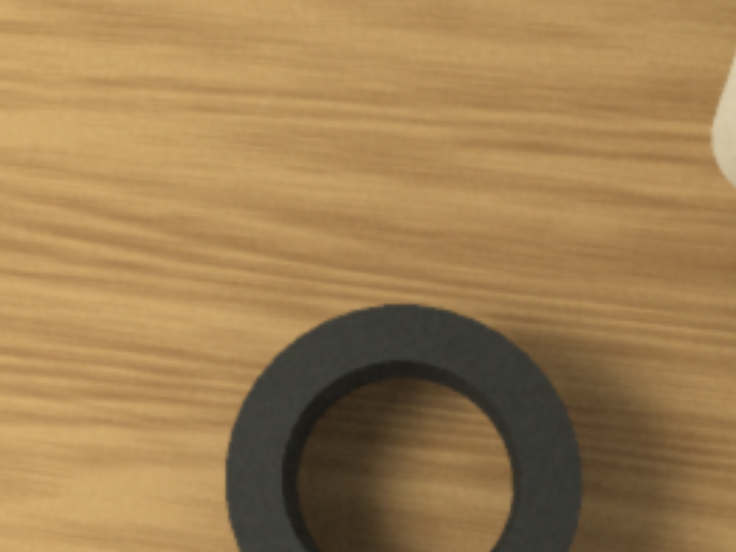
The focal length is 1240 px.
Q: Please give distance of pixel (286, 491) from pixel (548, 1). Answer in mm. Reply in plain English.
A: 205 millimetres or so.
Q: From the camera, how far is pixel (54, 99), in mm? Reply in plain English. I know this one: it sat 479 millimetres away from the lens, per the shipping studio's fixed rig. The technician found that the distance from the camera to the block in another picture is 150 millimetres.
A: The depth is 479 millimetres.
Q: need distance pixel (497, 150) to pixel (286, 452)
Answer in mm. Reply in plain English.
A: 140 millimetres
